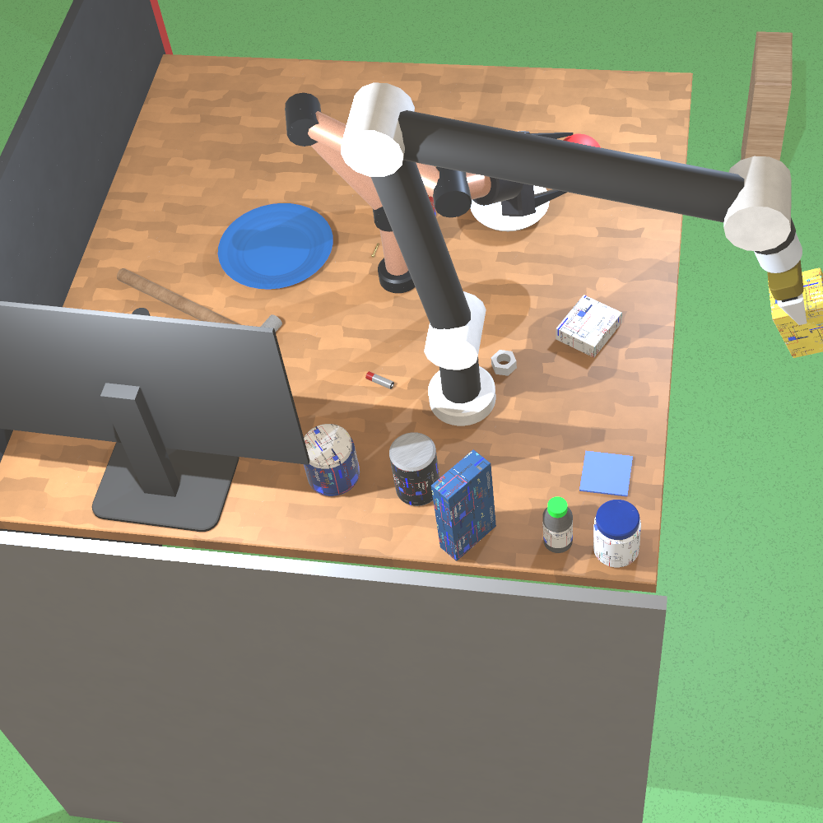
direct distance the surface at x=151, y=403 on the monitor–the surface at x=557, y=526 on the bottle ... 65cm
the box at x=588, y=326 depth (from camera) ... 242cm
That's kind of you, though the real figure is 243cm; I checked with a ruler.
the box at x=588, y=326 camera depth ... 243cm
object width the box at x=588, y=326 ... 8cm
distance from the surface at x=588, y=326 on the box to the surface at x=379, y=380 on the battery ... 37cm
